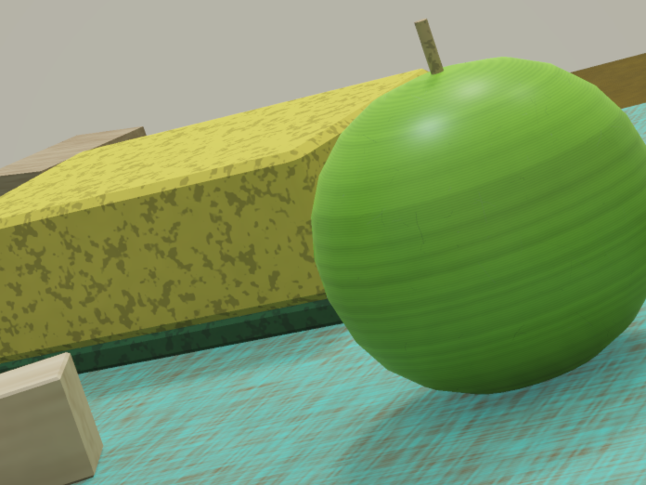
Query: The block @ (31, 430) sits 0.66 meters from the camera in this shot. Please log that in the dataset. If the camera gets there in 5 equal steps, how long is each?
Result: 0.132 meters
